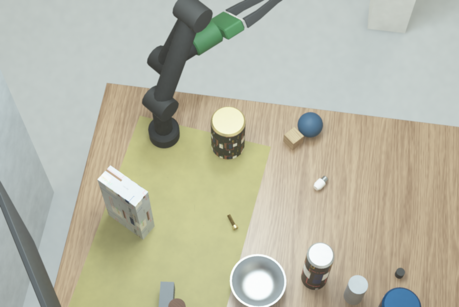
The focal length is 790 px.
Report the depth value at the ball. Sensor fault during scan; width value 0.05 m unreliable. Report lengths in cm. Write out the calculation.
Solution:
Actual size: about 5.5 cm
Edge pixels: (301, 133), (319, 115)
Size in pixels = sqrt((319 - 301)^2 + (133 - 115)^2) = 25 px
Distance = focal length * actual size / size in pixels = 790 * 5.5 / 25 = 173.8 cm
